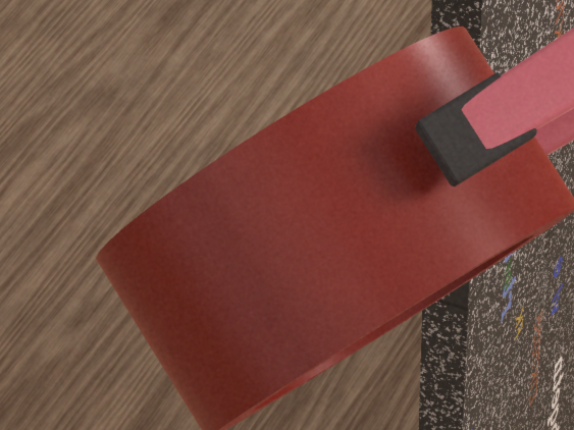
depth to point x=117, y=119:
87 inches
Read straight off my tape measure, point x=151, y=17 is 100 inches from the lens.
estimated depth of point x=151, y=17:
100 inches
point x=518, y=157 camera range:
26 inches
